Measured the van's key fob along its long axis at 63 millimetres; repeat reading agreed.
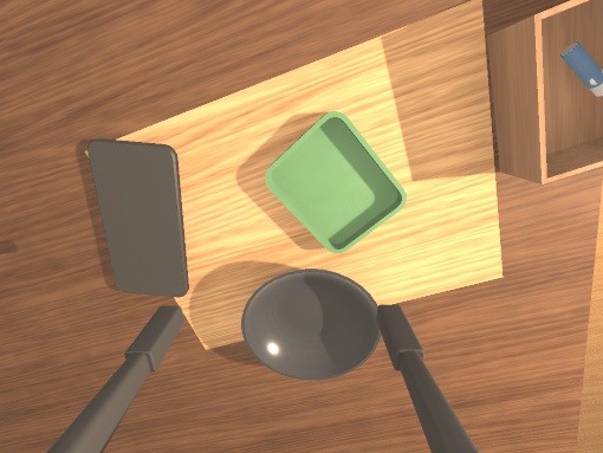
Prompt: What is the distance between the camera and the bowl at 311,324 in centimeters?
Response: about 29.6 cm

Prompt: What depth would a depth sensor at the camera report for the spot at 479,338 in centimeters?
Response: about 30.2 cm

